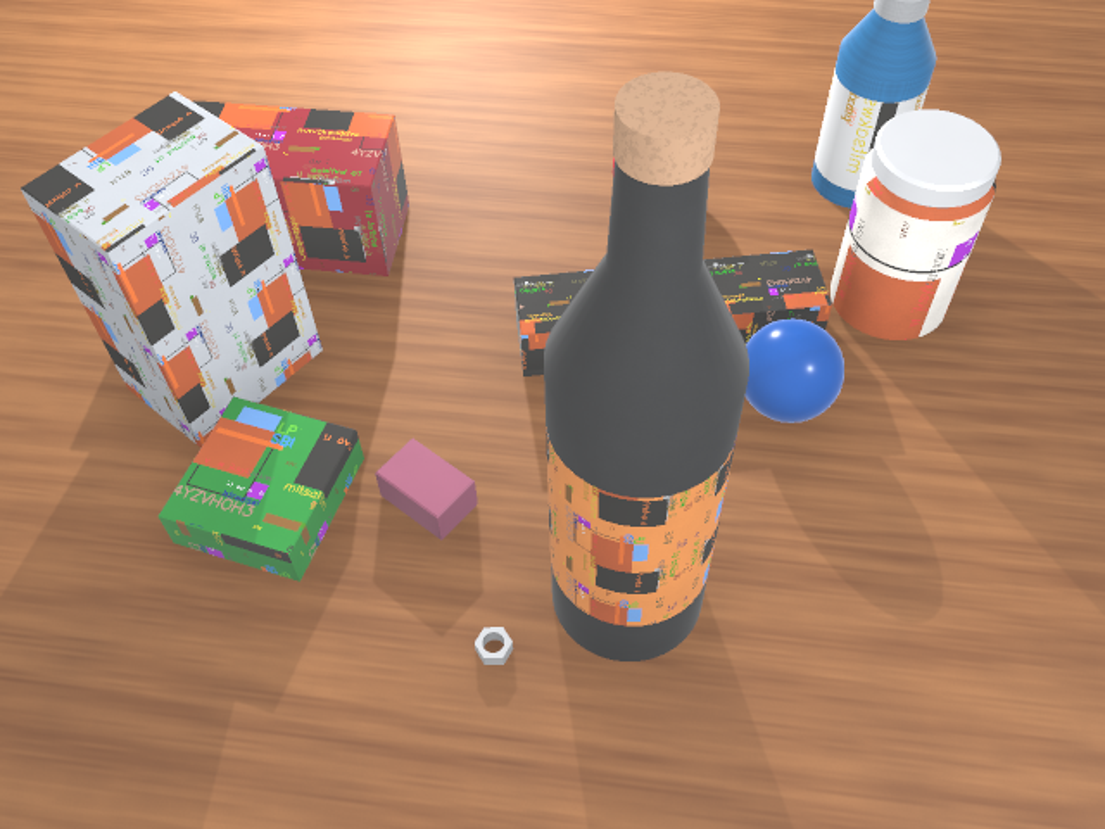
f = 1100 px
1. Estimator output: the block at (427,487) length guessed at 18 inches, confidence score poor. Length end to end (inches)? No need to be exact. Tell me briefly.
Probably 2 inches.
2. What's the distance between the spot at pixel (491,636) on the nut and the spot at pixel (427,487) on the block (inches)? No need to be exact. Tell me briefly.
Just about 3 inches.
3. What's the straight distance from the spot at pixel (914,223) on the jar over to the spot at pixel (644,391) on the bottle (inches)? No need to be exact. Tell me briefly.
Around 11 inches.
